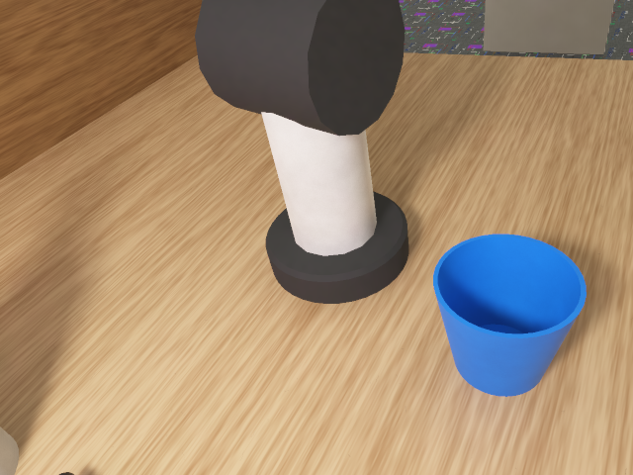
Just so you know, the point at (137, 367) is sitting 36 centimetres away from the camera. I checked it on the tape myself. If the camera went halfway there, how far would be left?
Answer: 18 centimetres
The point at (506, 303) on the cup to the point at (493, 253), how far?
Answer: roughly 3.9 centimetres
